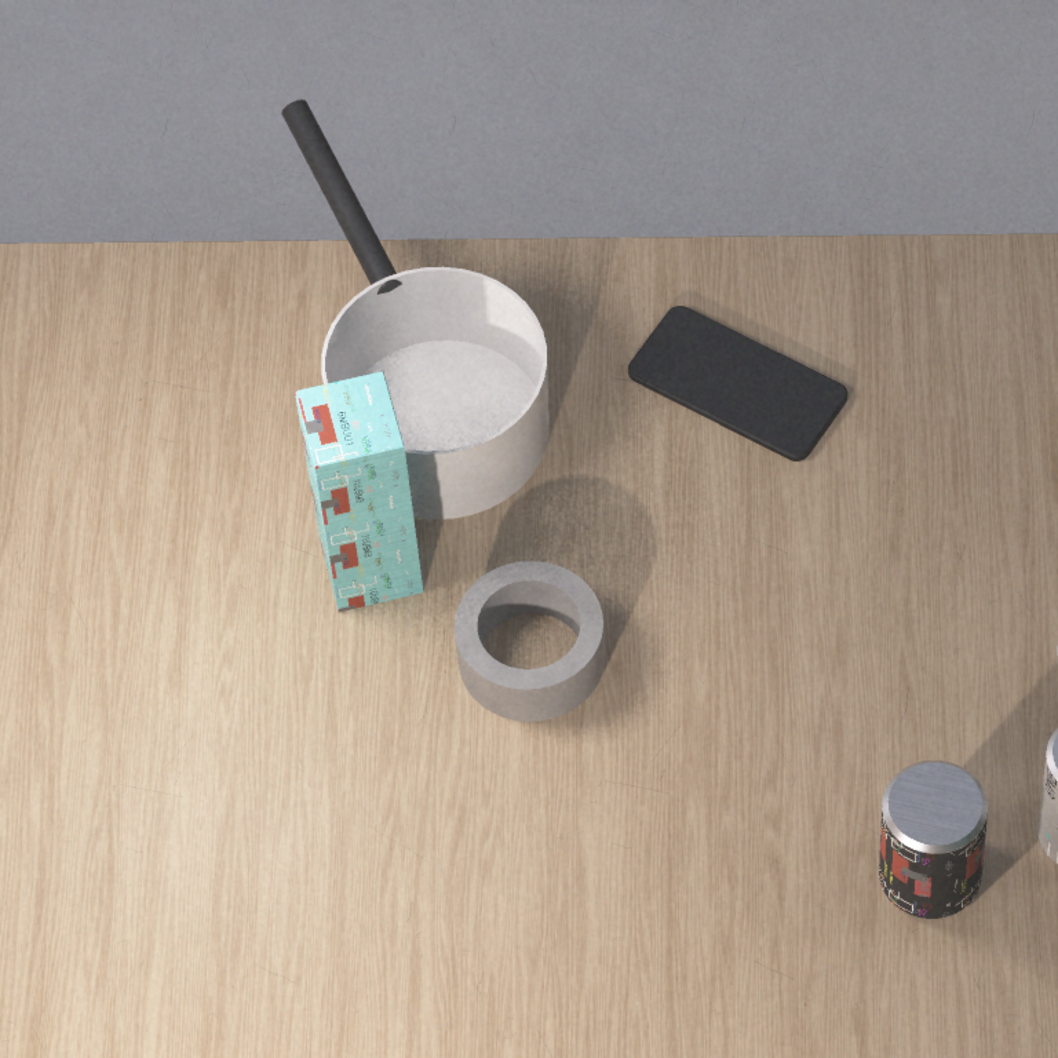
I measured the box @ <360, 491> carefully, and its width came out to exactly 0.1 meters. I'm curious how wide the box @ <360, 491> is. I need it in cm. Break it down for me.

Actual span = 10.0 cm (given)
So the width is 10.0 cm.
